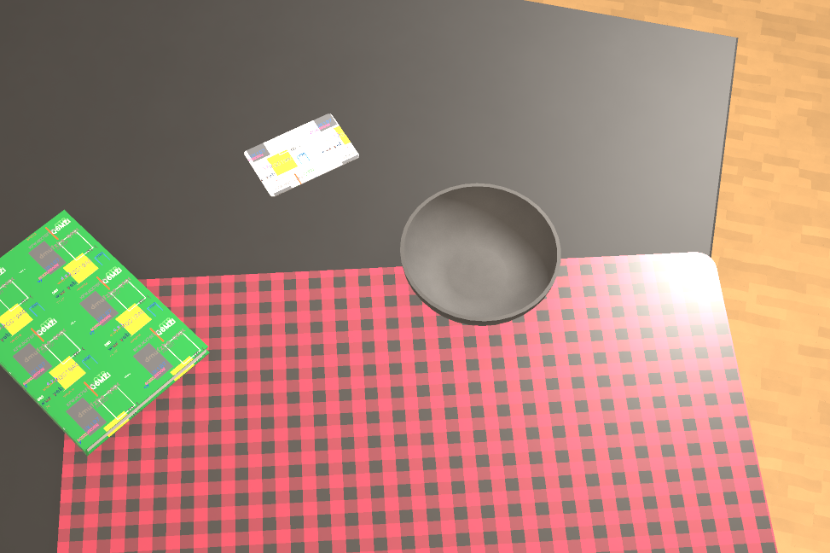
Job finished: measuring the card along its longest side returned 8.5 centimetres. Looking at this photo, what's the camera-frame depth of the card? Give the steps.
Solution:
Physical span = 8.5 cm (given)
Edges: (257, 174), (345, 134)
Apparent span = √((345 - 257)² + (174 - 134)²) = 97 px
Focal length ≈ 1290 px
Distance from the camera = focal length · physical span / apparent span = 1290 · 8.5 / 97 = 113.0 cm
